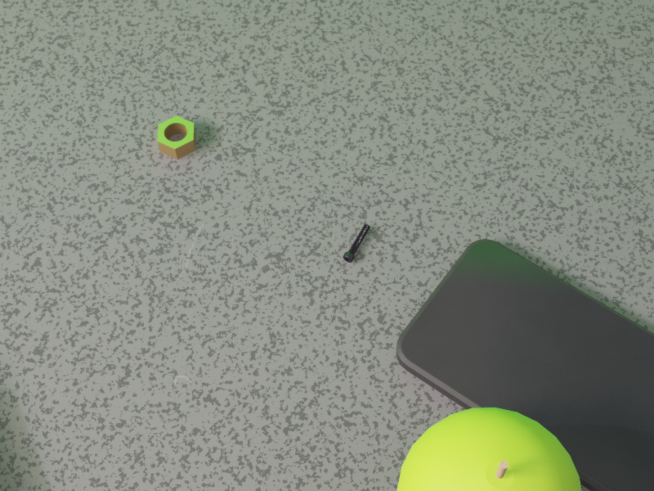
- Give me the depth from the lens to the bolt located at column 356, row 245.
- ~0.424 m
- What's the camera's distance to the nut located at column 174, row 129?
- ~0.456 m
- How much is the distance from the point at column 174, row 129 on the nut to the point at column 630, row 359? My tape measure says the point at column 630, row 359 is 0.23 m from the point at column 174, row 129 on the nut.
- 0.23 m
